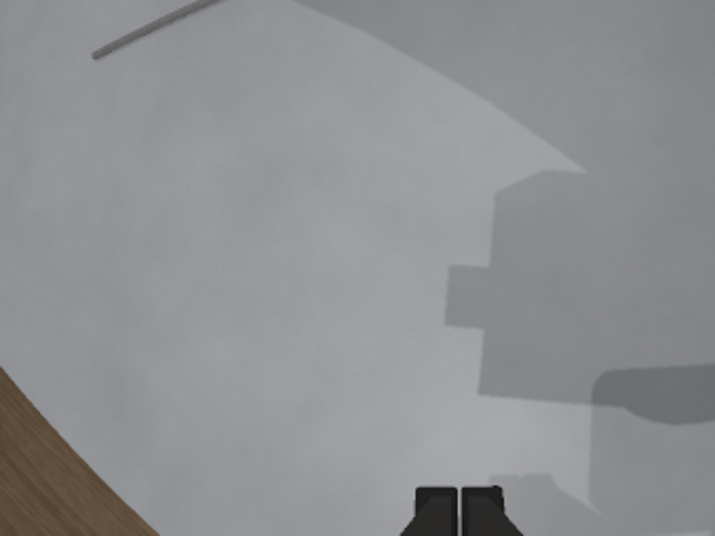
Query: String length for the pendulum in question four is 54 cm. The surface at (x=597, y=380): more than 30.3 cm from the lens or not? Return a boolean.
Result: false
